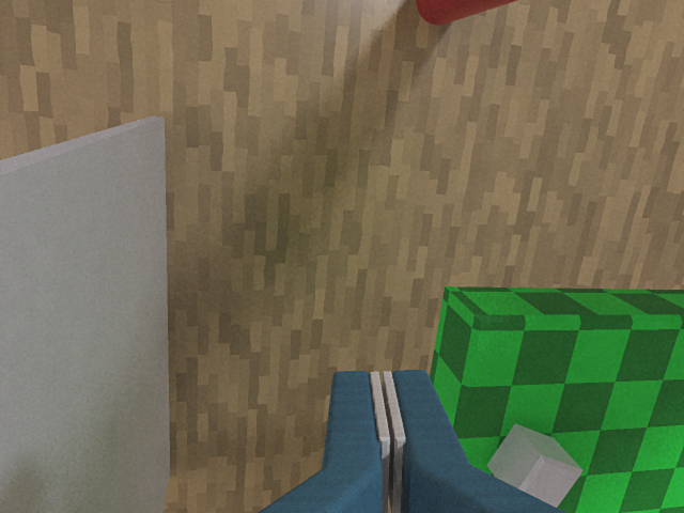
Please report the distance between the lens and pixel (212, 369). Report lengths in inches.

Roughly 40.5 inches.

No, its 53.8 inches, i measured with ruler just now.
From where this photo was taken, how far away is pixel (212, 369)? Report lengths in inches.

53.8 inches.

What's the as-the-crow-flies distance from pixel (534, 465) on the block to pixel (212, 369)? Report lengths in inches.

Roughly 49.3 inches.

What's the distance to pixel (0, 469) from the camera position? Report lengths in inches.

Roughly 14.1 inches.

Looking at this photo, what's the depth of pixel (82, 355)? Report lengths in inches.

Roughly 21.8 inches.

